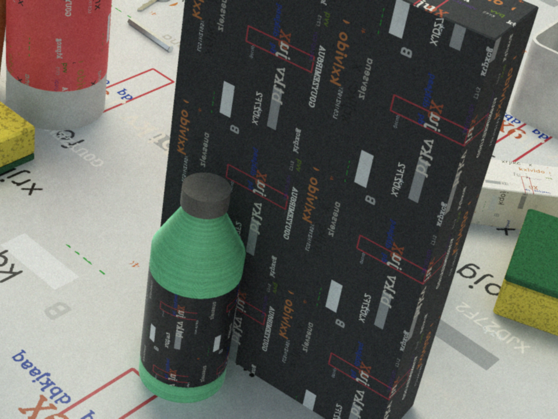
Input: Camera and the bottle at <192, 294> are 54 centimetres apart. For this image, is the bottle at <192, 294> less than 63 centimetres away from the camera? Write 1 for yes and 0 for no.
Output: 1
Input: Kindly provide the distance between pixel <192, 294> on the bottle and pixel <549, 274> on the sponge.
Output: 23 centimetres.
